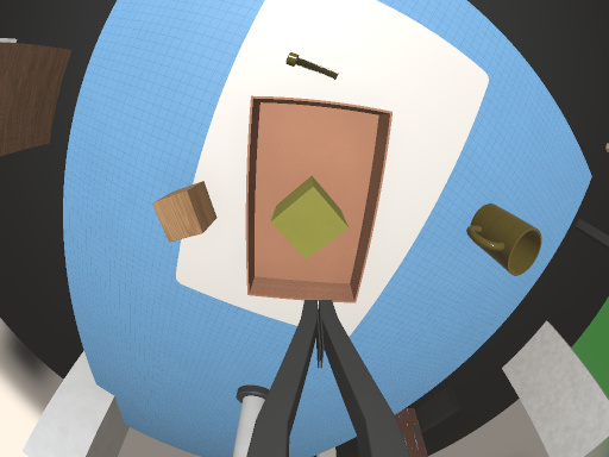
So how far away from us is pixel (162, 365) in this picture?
Pixel (162, 365) sits about 456mm away.

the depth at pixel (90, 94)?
Depth: 231mm.

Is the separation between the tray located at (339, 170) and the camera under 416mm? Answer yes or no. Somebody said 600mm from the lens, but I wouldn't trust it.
yes

